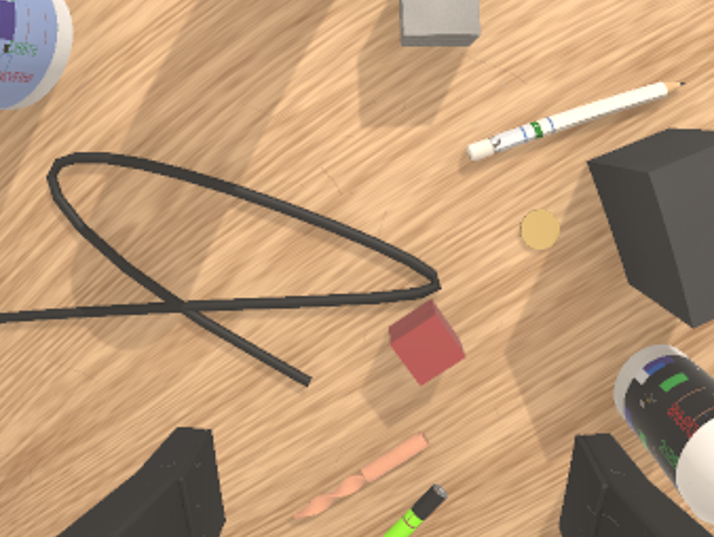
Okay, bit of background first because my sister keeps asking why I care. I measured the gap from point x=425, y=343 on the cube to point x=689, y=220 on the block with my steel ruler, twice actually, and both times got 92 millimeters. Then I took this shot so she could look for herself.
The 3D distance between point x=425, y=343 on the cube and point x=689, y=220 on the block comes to 92 millimeters.
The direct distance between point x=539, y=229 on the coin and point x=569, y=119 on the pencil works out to 40 millimeters.
